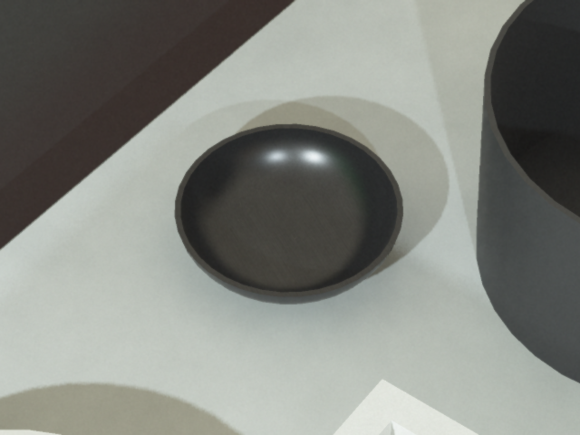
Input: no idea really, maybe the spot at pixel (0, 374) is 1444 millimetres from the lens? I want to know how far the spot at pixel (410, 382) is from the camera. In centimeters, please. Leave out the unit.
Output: 113.7
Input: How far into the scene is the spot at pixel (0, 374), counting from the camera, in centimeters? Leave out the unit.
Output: 114
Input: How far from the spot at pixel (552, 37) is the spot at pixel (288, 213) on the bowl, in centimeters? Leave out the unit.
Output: 16
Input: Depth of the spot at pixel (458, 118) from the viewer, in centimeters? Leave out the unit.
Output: 125.1
